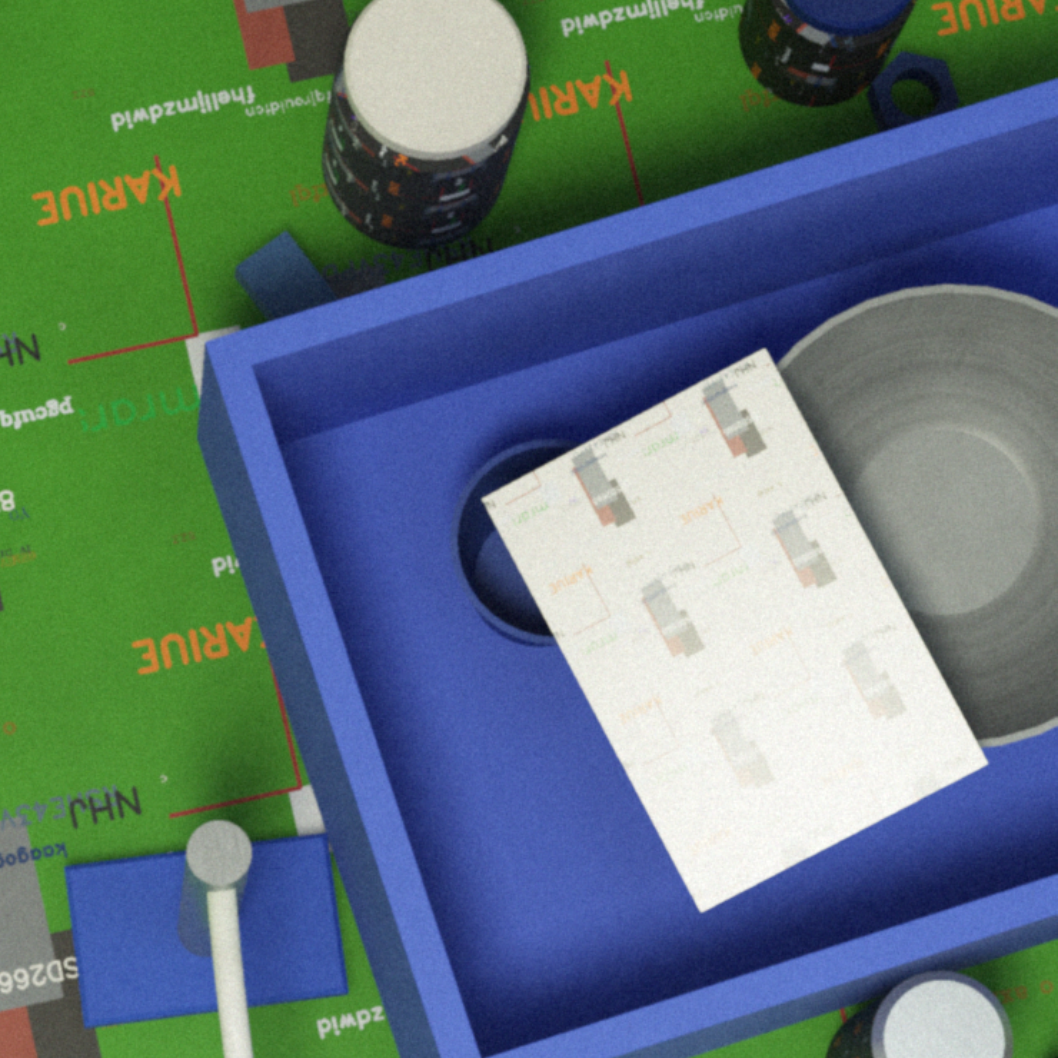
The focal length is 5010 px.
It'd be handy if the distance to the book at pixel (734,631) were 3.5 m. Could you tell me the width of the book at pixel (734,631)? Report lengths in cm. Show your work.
Depth ≈ 188.7 cm
Edge pixels: (592, 707), (876, 555)
Size in pixels = sqrt((876 - 592)^2 + (707 - 555)^2) = 322 px
Physical size = depth * size in pixels / focal length = 188.7 * 322 / 5010 = 12.1 cm
